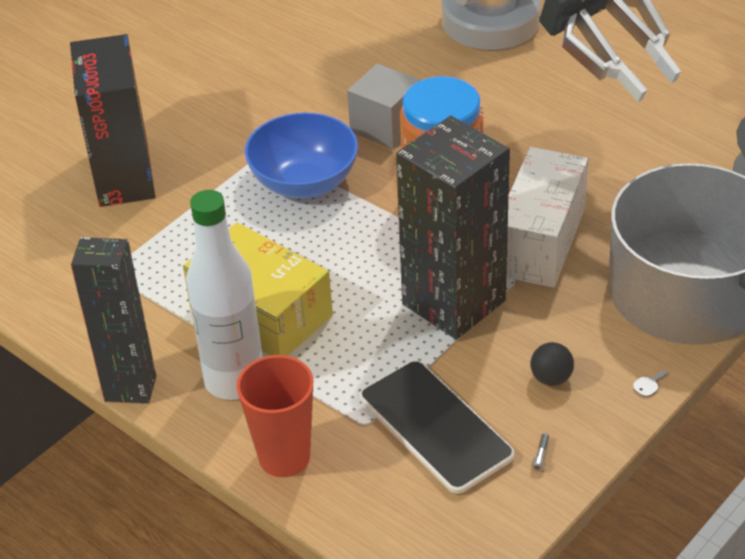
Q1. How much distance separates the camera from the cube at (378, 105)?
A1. About 1.74m.

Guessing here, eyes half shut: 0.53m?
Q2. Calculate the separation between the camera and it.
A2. About 1.74m.

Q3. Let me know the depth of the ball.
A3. About 1.48m.

